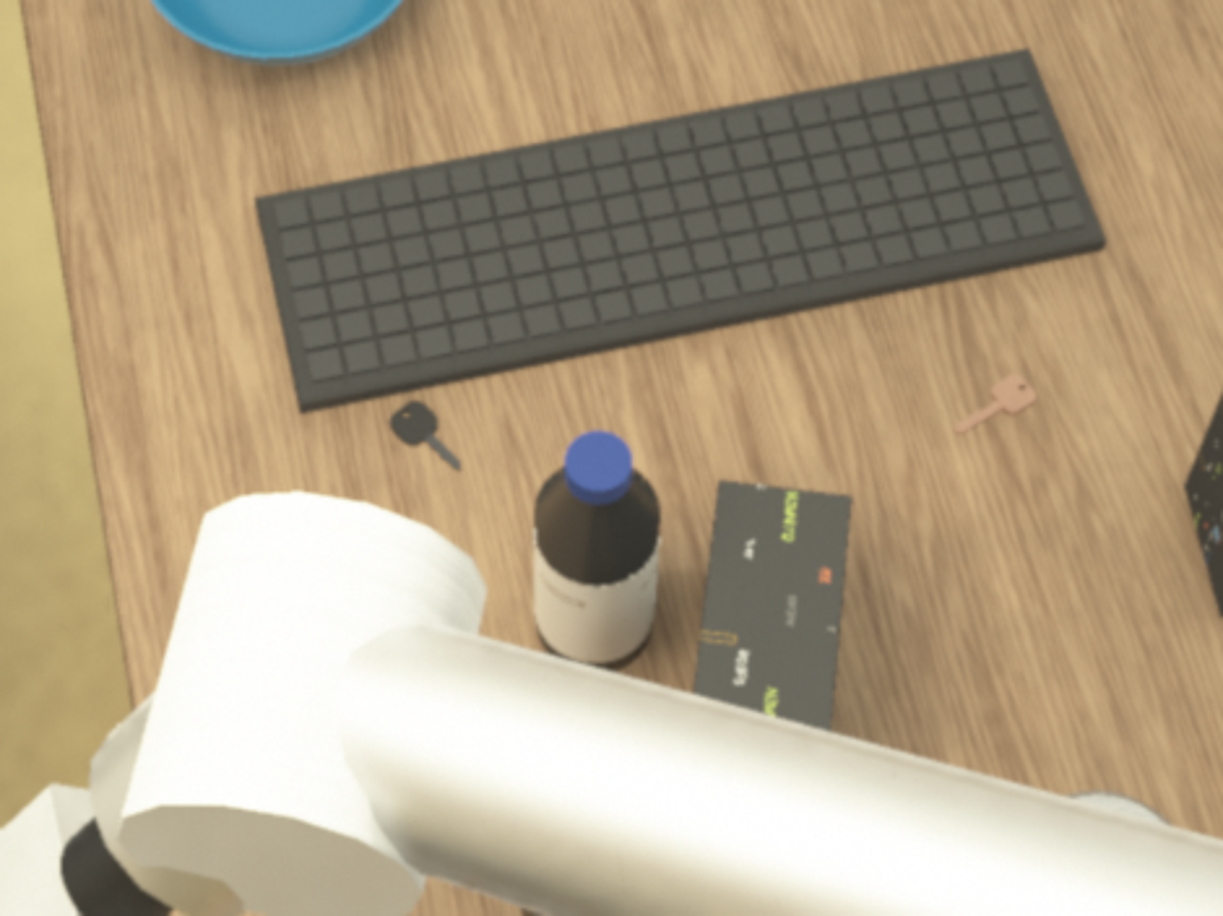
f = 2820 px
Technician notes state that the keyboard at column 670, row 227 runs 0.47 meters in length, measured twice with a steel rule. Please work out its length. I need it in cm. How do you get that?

Physical size ≈ 47.0 cm (as stated)
So the length is 47.0 cm.
